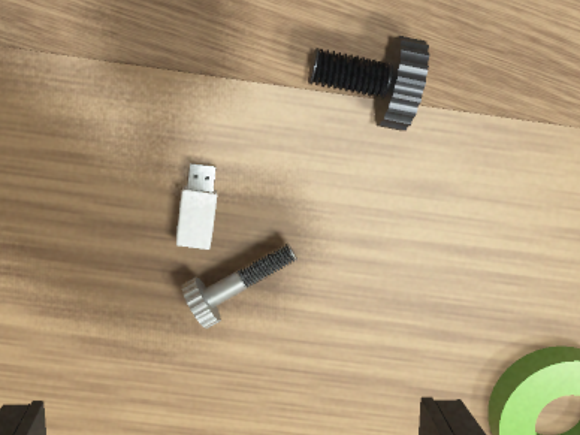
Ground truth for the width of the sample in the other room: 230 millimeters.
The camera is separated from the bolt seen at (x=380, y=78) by 358 millimeters.
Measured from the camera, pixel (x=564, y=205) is 403 millimeters away.
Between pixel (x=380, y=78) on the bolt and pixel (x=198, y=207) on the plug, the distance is 98 millimeters.
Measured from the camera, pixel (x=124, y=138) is 381 millimeters away.
